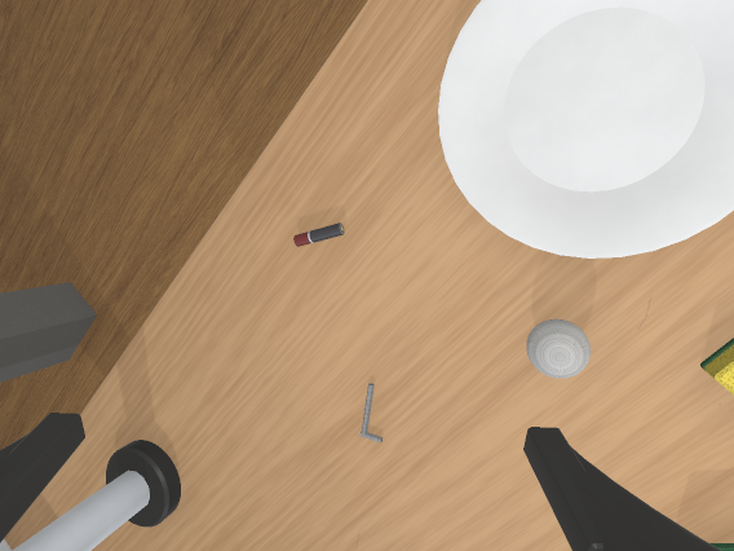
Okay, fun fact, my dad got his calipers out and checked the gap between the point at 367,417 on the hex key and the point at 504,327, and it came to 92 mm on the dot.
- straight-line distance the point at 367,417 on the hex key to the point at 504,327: 92 mm
